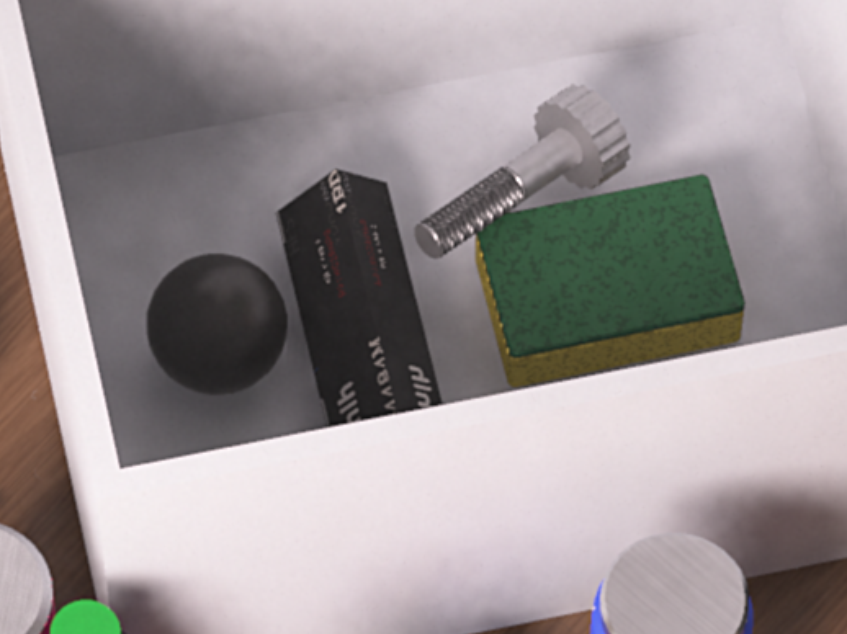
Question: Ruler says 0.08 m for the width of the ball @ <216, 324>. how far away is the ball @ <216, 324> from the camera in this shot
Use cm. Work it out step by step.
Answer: True span = 8.0 cm (given)
Endpoints: (146, 324), (286, 324)
Span in pixels = 286 - 146 = 140 px
Focal length ~ 5470 px
Distance from the camera = focal length * true span / span in pixels = 5470 * 8.0 / 140 = 312.6 cm
